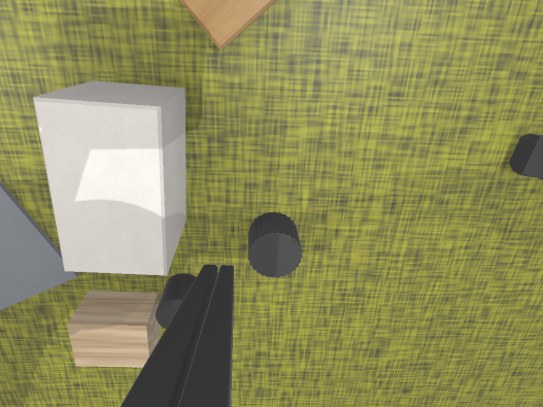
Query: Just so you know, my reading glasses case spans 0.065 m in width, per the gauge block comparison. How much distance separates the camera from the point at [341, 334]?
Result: 0.22 m
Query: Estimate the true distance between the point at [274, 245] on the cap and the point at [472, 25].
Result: 0.13 m
